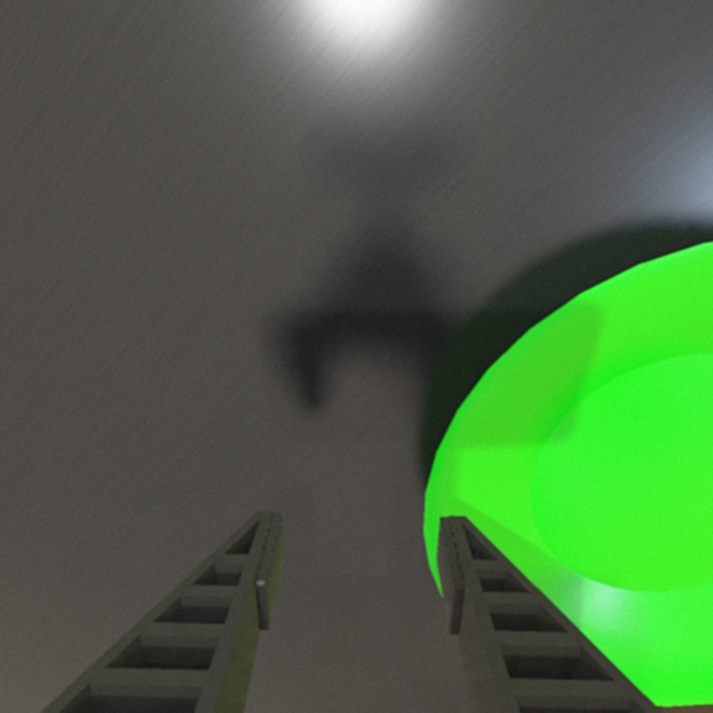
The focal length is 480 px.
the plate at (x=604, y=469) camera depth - 139 millimetres
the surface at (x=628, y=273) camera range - 103 millimetres
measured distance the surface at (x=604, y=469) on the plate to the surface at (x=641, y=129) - 90 millimetres
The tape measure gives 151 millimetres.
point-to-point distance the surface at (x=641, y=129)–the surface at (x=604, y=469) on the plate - 151 millimetres
